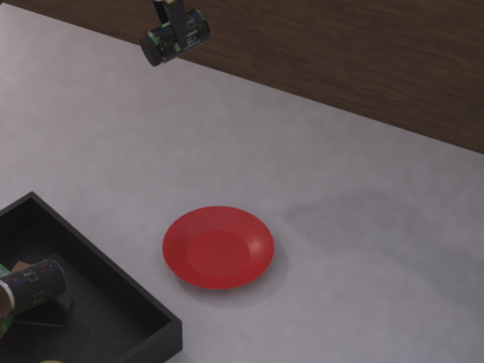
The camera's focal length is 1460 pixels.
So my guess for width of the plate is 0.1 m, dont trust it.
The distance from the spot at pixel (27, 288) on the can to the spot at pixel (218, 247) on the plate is 0.4 m.
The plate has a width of 0.2 m.
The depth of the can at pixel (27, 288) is 2.4 m.
